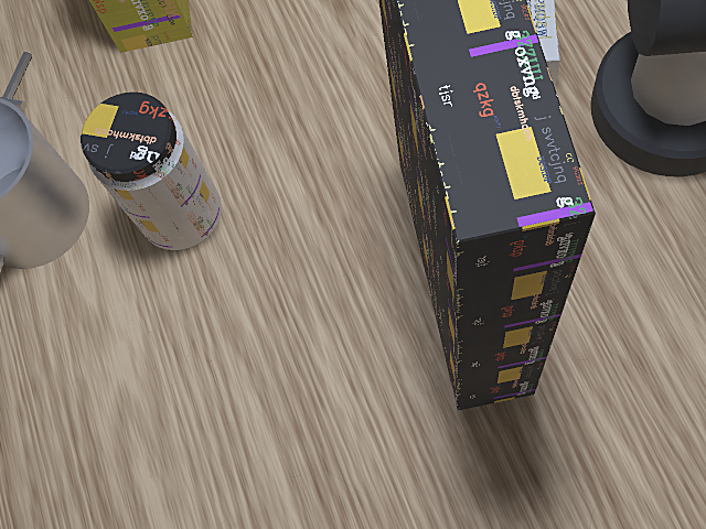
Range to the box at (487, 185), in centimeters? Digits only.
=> 33.7
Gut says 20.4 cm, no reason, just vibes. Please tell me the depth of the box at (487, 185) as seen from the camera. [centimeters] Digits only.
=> 33.7
